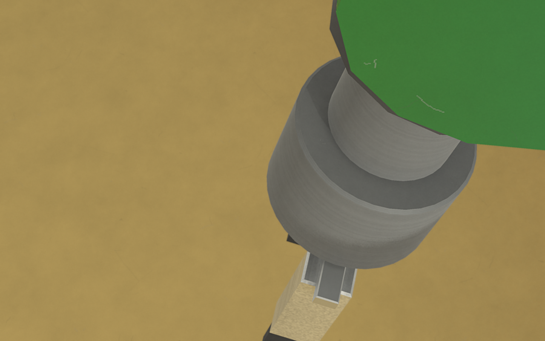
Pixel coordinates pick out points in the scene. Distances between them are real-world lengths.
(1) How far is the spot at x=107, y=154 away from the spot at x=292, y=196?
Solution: 127.9 centimetres
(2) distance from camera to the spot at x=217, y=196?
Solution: 159.4 centimetres
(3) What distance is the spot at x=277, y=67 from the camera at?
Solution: 173 centimetres
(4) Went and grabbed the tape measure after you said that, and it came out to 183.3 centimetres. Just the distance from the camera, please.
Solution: 183.3 centimetres
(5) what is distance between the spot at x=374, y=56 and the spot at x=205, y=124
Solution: 149.8 centimetres
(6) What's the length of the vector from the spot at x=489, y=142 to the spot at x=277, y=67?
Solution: 154 centimetres
